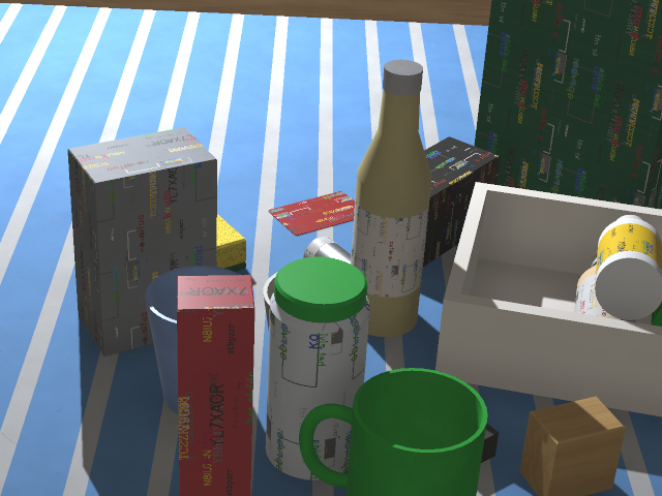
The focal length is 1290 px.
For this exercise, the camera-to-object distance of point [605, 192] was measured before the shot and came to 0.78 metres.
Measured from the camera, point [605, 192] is 0.78 metres away.
